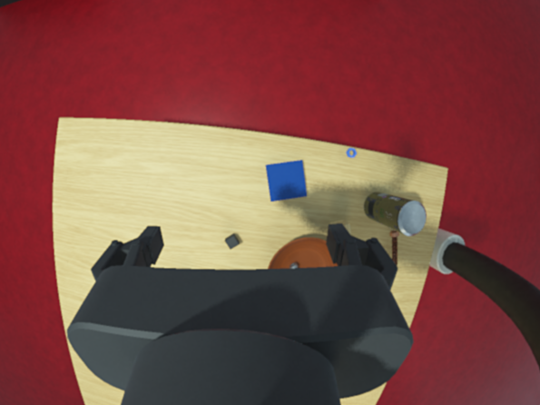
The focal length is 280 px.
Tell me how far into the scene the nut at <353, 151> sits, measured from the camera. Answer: 48 cm.
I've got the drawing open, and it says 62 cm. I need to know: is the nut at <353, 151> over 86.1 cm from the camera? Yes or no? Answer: No.
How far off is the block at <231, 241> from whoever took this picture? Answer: 60.4 cm.
